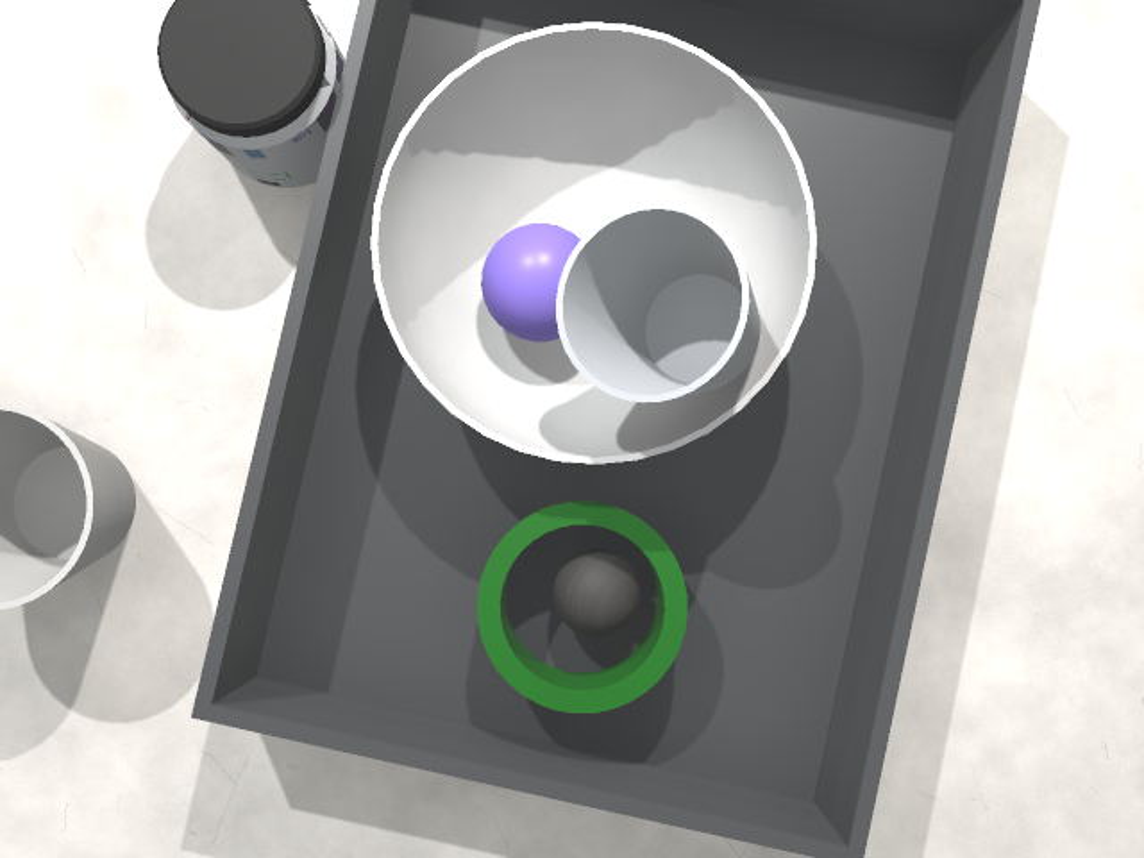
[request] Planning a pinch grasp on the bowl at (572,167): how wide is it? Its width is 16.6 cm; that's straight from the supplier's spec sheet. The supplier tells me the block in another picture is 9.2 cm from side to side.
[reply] 16.6 cm
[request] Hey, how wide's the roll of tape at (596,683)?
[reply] 8.1 cm
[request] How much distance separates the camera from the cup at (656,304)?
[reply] 45.8 cm
